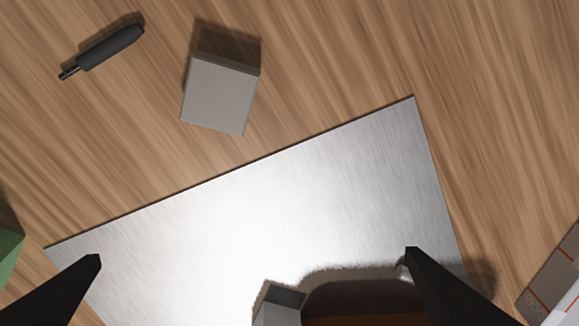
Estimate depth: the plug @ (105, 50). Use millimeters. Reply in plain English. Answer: About 191 mm.
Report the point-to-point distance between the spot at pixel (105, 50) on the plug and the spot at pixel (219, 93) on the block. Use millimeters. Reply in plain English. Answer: Roughly 59 mm.
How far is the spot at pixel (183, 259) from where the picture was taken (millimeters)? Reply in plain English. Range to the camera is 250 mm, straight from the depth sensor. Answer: I'll go with the given 250 mm.
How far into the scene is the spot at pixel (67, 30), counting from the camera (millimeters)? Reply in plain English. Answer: 193 mm from the camera.
